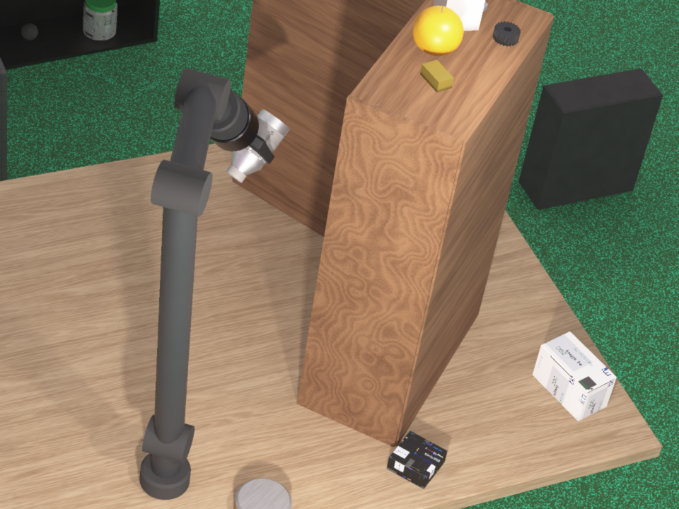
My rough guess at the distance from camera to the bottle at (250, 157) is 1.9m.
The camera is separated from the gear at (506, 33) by 2.65m.
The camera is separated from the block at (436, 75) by 2.56m.
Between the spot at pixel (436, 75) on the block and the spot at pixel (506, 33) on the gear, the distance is 0.16m.
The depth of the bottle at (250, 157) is 2.79m.
